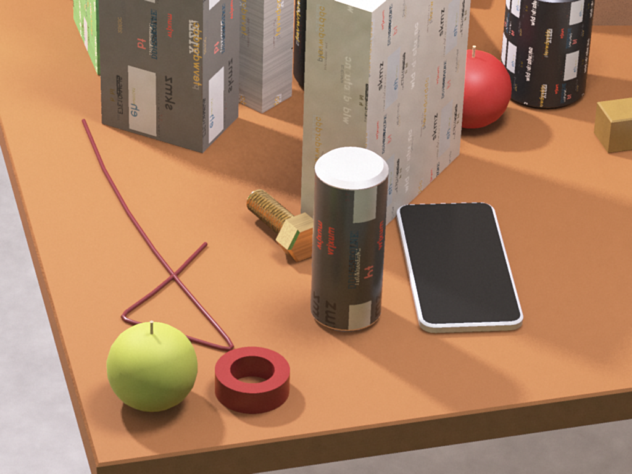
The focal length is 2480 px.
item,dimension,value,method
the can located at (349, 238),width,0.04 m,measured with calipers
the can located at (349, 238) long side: 0.11 m
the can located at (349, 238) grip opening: 0.04 m
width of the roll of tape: 0.04 m
